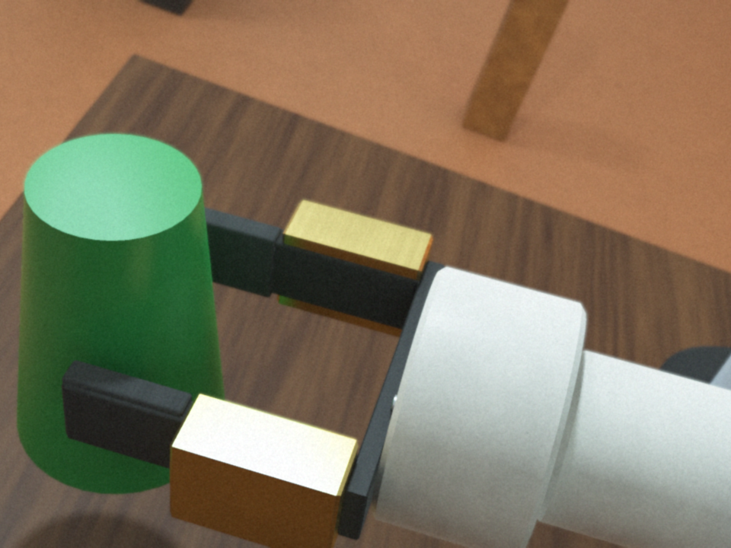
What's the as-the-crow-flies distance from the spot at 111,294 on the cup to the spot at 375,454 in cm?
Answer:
8cm
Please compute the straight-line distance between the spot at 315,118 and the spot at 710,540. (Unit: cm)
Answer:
158.9cm
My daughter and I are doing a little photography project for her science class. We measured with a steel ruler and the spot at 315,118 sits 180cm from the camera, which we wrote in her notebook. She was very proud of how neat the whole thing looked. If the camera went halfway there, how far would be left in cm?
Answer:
90cm
